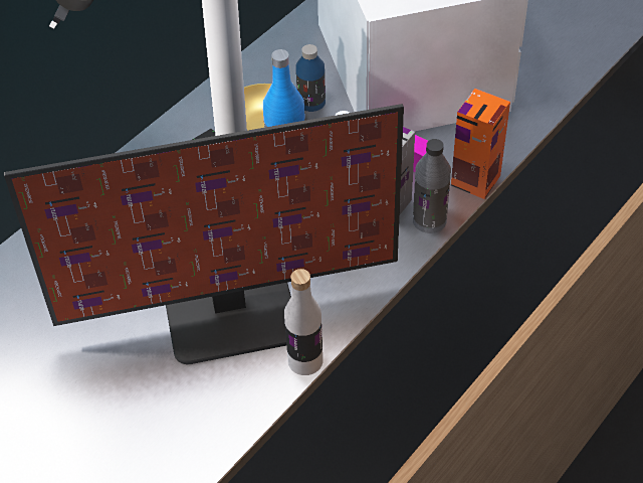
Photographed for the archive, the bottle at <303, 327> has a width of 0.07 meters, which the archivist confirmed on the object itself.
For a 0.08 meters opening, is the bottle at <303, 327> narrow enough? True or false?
True.
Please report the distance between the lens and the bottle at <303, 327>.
About 2.3 meters.
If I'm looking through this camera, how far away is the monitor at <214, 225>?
About 2.29 meters.
